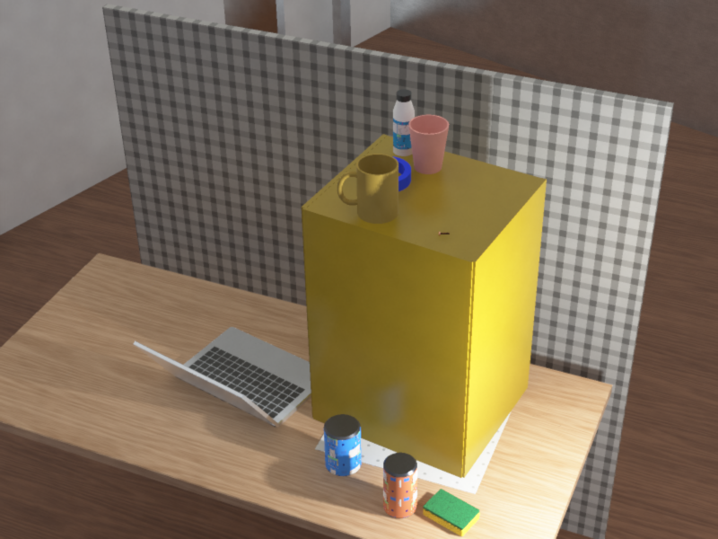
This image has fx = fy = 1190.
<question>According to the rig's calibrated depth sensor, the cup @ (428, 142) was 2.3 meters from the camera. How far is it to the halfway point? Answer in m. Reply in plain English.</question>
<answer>It works out to 1.15 meters.</answer>
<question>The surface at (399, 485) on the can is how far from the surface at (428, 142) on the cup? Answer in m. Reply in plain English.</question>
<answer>It comes to 0.66 meters.</answer>
